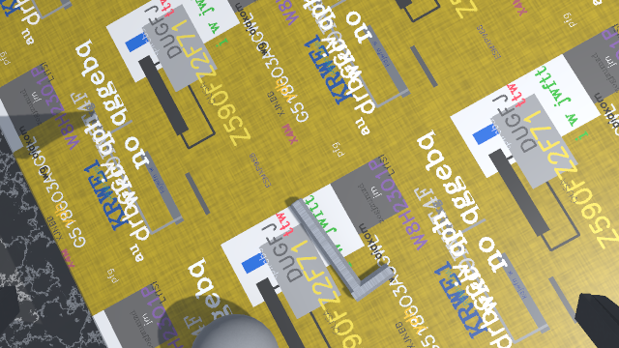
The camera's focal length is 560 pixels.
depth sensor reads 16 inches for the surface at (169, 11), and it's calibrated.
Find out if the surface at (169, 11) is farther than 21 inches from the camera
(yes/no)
No
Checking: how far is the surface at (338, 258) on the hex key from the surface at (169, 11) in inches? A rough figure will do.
8 inches
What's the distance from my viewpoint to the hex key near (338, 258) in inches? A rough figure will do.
15 inches
